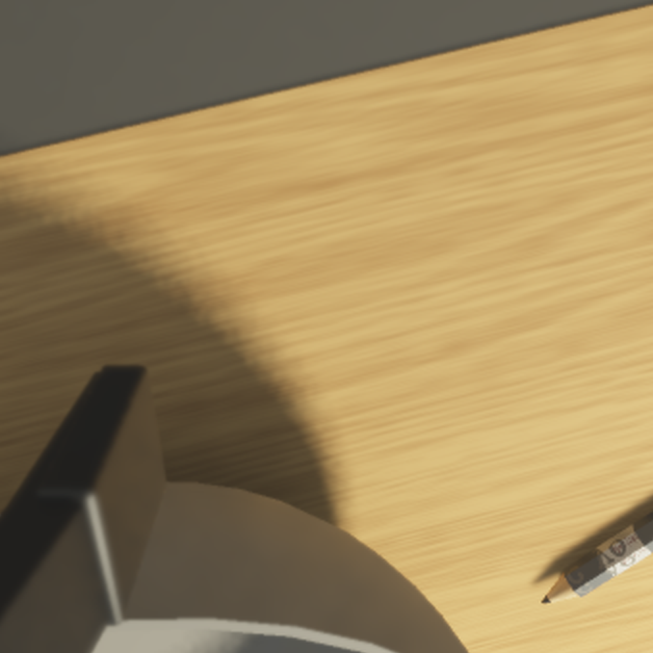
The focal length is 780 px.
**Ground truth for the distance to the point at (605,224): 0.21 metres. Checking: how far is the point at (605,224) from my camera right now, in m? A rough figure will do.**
0.21 metres.

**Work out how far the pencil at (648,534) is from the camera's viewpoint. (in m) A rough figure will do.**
0.28 metres.

